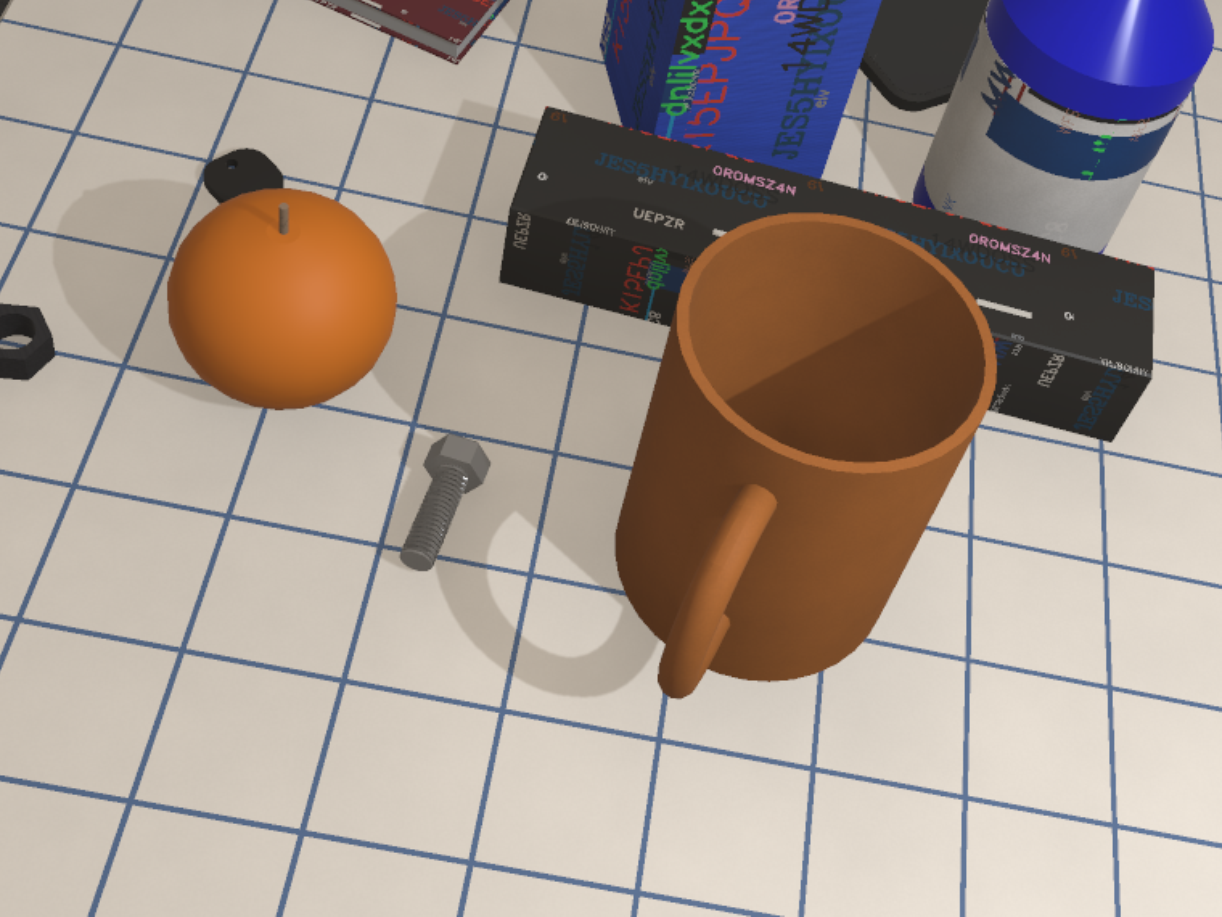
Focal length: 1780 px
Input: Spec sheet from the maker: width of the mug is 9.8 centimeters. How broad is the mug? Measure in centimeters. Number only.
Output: 9.8
